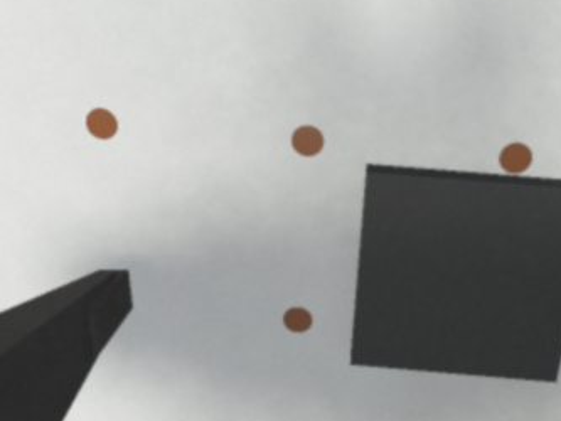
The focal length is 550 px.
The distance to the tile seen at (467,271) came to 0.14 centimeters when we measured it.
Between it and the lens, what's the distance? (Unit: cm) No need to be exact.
0.14 centimeters can't be right. It looks like about 12 centimeters.
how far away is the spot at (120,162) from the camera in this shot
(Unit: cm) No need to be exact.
~13 centimeters
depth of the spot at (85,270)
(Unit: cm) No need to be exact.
~15 centimeters
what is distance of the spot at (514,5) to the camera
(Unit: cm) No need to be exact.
~10 centimeters
